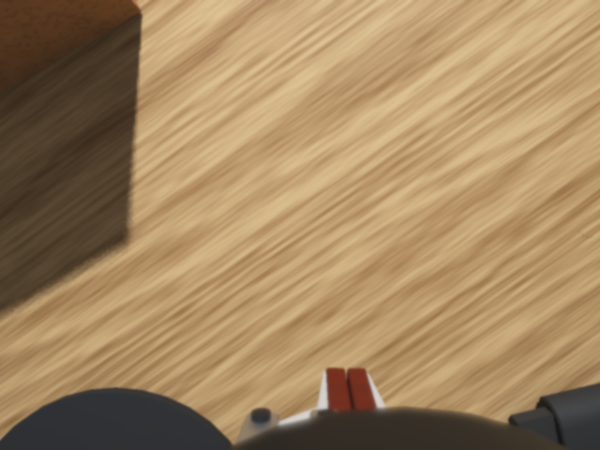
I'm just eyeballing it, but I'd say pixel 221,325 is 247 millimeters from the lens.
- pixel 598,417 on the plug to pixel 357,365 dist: 77 millimeters
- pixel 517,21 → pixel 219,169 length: 112 millimeters
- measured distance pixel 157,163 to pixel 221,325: 59 millimeters
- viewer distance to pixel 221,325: 156 millimeters
